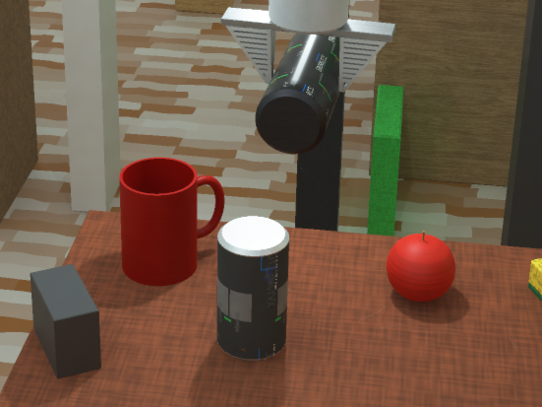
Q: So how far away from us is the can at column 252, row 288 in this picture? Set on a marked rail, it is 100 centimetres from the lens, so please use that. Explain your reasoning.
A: Distance from the camera = 100.0 cm (as stated)
Answer: 100.0 cm
